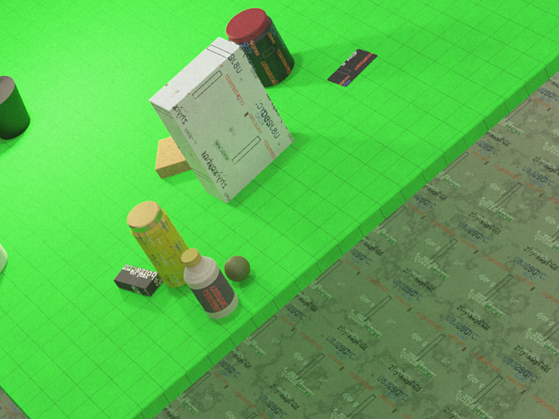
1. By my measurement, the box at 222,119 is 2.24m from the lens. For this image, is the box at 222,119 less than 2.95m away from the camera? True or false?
True.
